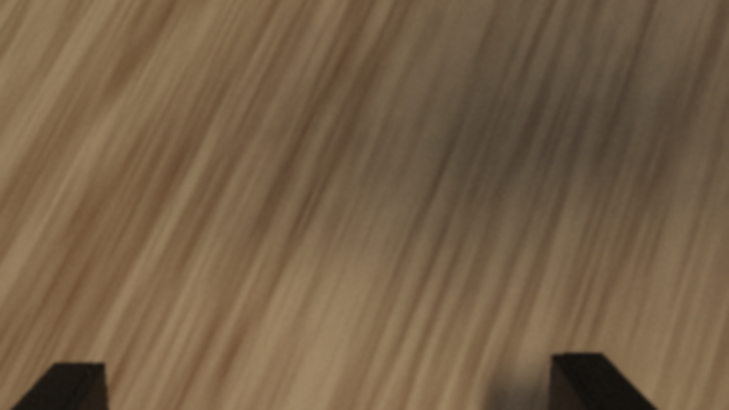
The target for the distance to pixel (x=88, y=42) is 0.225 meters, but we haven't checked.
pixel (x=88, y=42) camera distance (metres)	0.283
